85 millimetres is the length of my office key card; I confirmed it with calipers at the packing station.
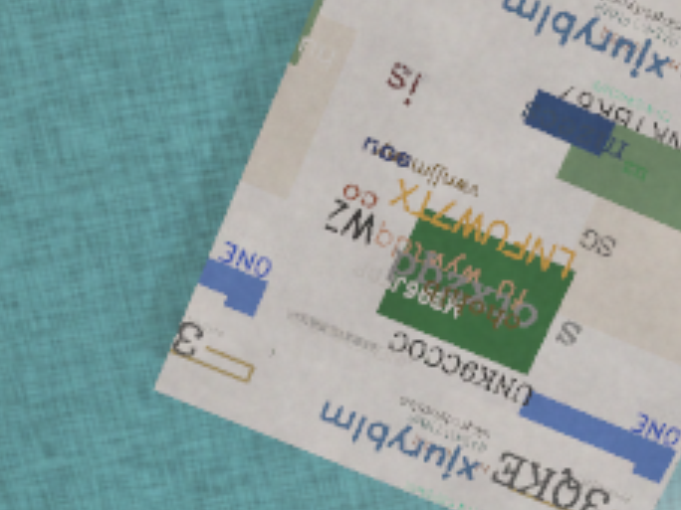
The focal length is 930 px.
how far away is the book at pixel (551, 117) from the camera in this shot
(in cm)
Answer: Roughly 28.7cm
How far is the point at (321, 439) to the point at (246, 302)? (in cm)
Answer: Roughly 5.3cm
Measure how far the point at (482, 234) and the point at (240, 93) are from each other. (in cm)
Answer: Roughly 9.2cm
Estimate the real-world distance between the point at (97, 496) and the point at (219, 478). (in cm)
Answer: Roughly 4.4cm
